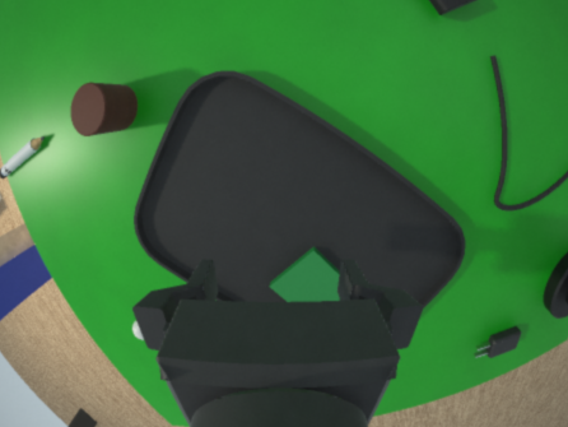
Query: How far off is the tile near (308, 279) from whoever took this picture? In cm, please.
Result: 21.6
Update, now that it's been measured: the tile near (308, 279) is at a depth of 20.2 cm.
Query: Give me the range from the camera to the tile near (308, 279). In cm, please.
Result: 20.2
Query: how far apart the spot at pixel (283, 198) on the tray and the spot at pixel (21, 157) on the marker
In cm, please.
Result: 27.7
